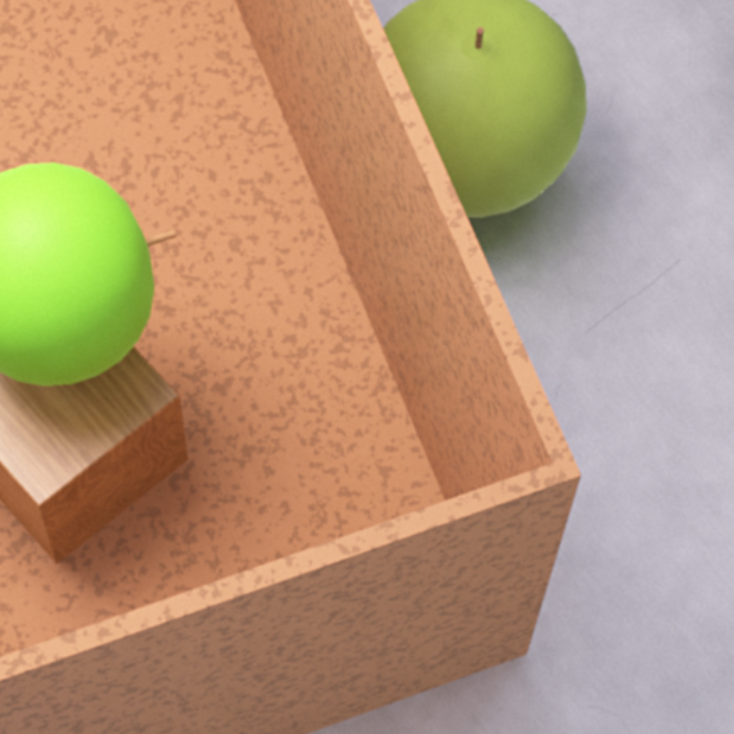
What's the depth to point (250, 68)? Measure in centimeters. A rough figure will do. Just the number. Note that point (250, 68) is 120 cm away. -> 120
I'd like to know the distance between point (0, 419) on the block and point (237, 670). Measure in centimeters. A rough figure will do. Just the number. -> 18
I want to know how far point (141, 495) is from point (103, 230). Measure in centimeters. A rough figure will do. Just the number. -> 17
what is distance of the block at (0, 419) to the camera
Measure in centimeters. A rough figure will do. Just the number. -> 104
